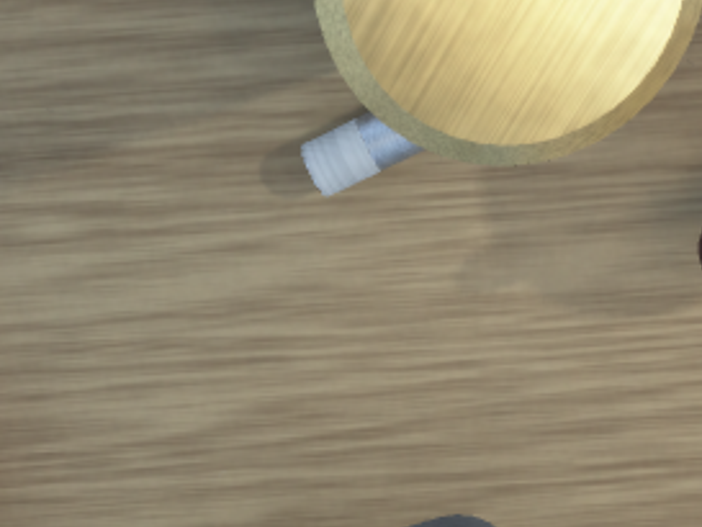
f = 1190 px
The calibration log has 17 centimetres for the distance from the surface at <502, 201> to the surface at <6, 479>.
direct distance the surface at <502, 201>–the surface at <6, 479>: 17 centimetres
